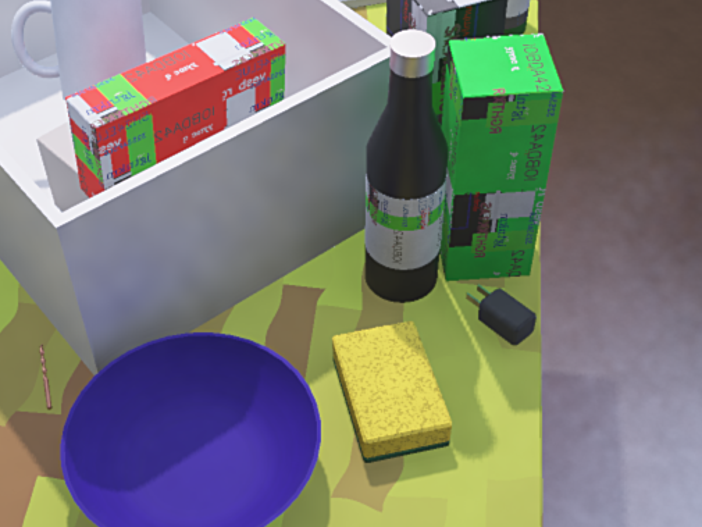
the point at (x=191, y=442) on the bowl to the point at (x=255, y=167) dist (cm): 21
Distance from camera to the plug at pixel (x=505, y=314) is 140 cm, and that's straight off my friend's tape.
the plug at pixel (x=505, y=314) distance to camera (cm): 140
